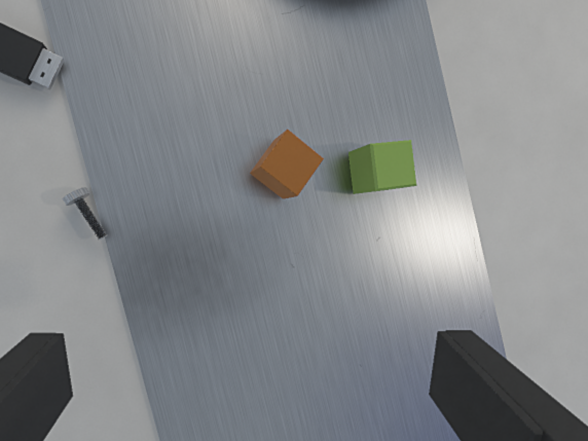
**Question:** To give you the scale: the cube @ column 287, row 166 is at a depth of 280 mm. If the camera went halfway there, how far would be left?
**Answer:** 140 mm

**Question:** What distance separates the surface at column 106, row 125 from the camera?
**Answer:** 266 mm

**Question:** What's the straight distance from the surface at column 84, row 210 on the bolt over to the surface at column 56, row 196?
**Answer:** 33 mm

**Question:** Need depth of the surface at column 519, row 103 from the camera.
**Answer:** 419 mm

